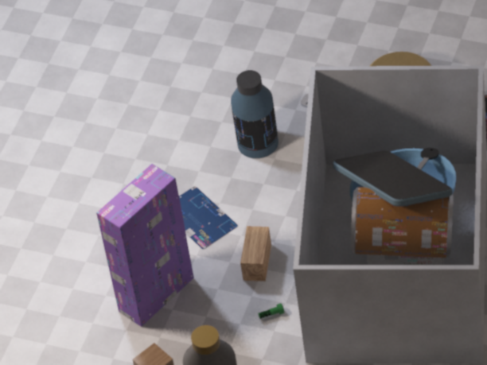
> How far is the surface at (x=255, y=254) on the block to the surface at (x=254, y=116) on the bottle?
Straight line: 0.18 metres.
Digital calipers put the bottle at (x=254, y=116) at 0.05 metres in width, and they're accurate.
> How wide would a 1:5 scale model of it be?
That comes to 0.01 metres.
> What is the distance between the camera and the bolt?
Depth: 2.88 metres.
